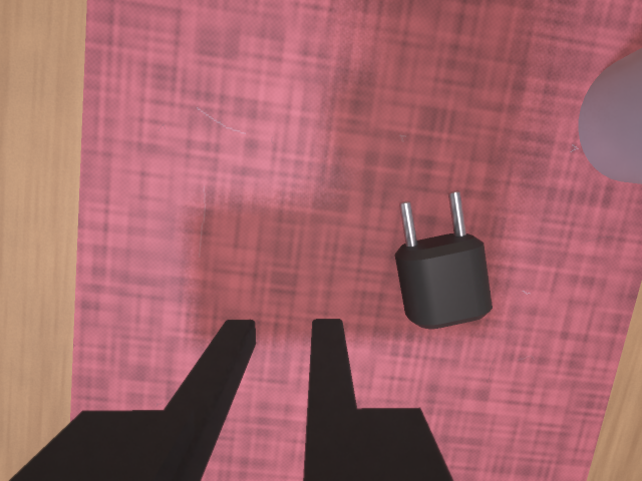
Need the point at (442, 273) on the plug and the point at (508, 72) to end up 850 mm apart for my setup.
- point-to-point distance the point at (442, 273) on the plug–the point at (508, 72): 84 mm
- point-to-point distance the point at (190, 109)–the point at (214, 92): 11 mm
